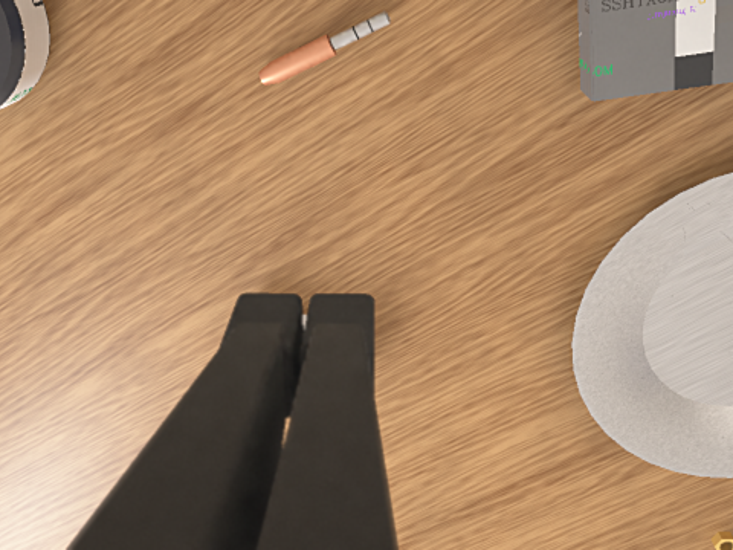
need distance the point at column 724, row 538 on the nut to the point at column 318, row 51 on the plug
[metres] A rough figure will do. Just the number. 0.39
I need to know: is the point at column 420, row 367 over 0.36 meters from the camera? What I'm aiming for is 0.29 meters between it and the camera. Yes.
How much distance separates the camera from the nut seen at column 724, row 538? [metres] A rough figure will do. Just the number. 0.47
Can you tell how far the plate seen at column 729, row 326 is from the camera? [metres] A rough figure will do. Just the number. 0.41
